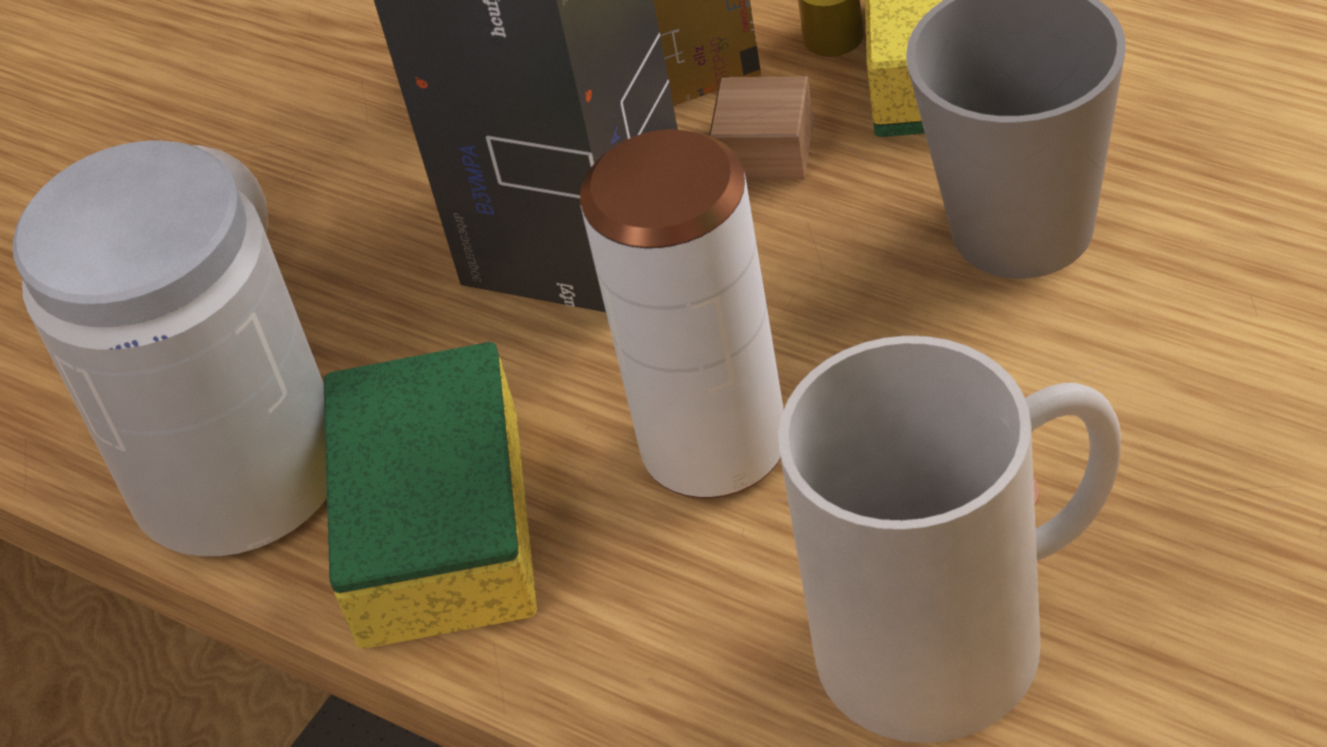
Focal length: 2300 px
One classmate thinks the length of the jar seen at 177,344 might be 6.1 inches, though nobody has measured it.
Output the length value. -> About 5.9 inches.
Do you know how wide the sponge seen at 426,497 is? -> Looks like 2.7 inches.
